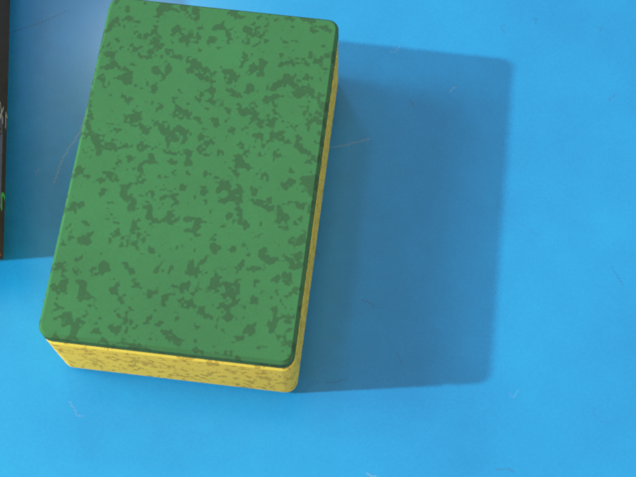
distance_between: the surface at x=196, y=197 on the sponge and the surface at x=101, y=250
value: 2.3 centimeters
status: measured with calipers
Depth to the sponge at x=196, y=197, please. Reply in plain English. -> 24.6 centimeters.
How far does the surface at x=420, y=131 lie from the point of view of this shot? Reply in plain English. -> The camera is 28 centimeters from the surface at x=420, y=131.
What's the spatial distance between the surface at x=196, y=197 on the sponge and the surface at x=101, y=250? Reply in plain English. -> It comes to 2.3 centimeters.
